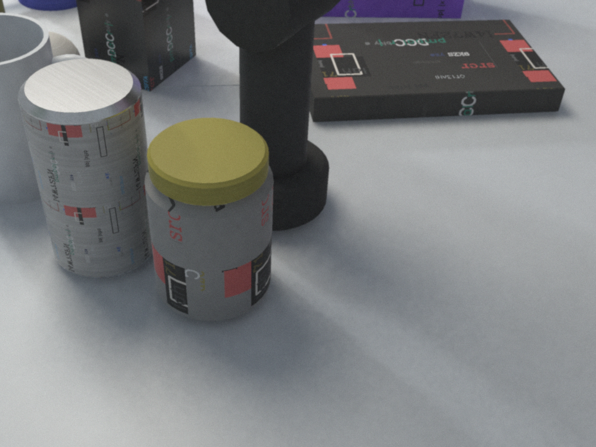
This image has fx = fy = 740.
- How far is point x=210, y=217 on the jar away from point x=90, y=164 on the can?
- Around 7.7 cm, point to point.
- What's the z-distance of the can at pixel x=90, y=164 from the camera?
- 41 cm or so.
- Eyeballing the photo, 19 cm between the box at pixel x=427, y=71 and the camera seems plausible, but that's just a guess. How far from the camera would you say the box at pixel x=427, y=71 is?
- Looks like 64.3 cm.
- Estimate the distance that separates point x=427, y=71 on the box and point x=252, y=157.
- Somewhere around 29.6 cm.
